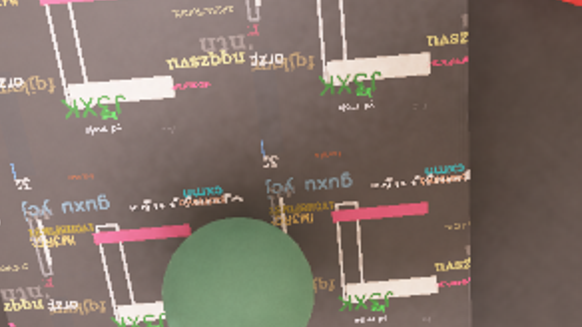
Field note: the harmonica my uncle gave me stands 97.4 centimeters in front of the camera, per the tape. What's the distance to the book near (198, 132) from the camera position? Around 23.4 centimeters
